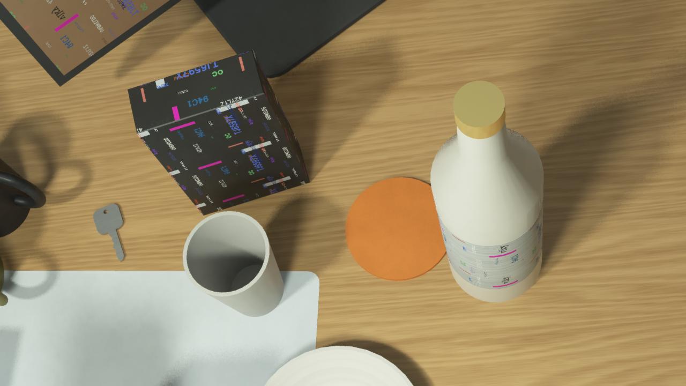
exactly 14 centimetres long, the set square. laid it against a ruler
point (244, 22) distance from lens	103.8 centimetres
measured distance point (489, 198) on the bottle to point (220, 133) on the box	23.2 centimetres
